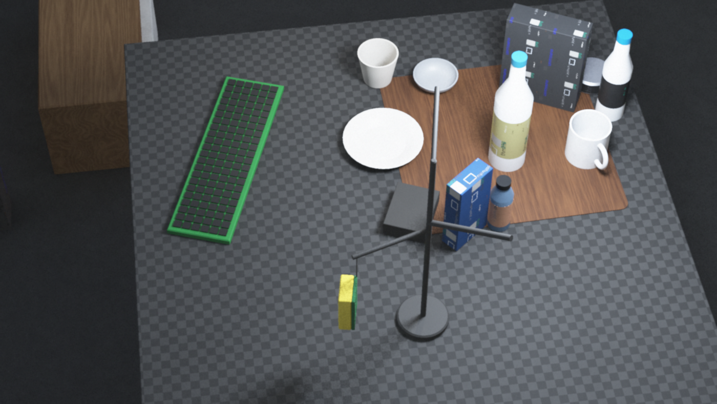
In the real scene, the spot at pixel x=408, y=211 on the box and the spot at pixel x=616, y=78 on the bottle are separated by 0.5 meters, point to point.
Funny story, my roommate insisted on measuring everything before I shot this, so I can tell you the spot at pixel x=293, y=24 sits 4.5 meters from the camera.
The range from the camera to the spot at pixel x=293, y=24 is 4.5 meters.
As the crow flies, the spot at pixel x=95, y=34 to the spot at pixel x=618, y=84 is 1.7 meters.
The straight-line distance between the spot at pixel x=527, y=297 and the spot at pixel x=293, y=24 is 1.9 meters.
